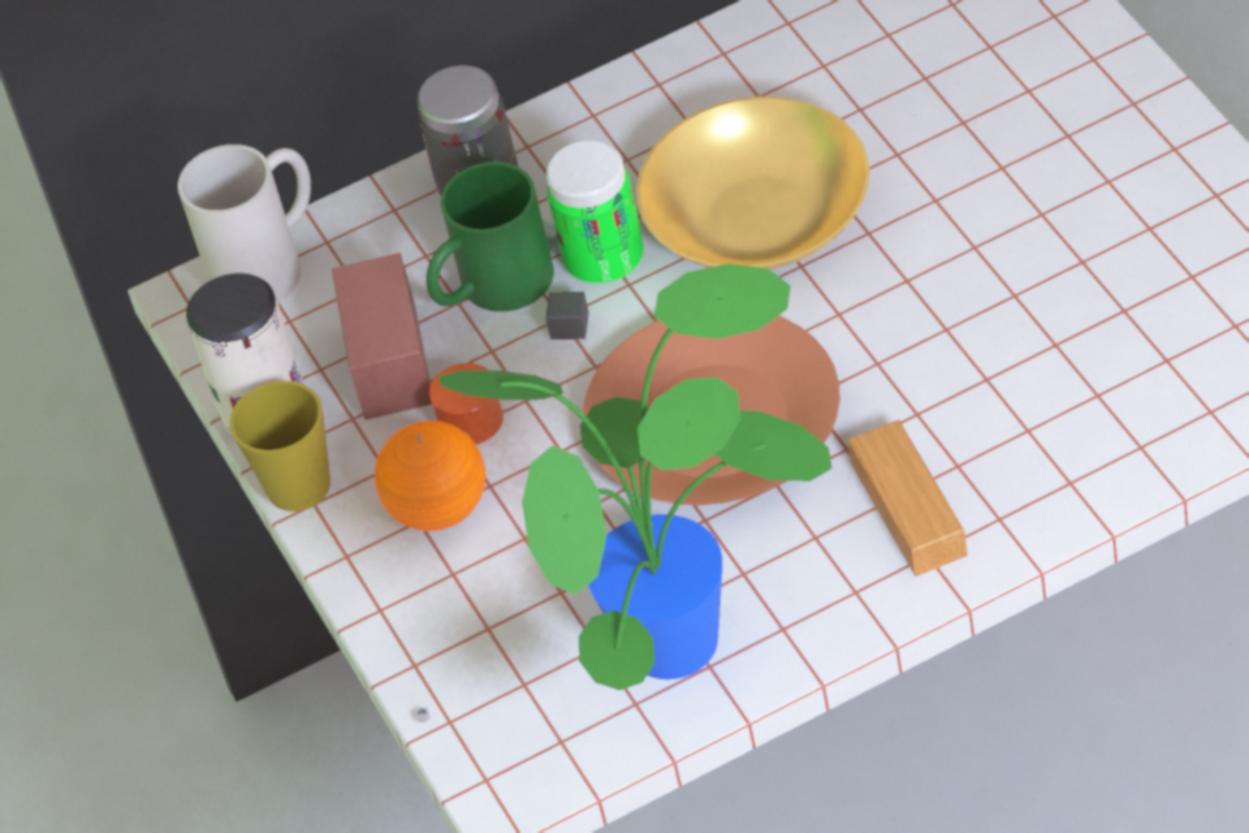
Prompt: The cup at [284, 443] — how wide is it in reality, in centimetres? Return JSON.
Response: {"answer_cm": 6}

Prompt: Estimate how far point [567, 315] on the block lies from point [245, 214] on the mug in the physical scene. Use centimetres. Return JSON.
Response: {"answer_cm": 25}

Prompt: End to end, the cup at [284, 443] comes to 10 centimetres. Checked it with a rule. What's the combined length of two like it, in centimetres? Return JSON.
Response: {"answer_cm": 20}

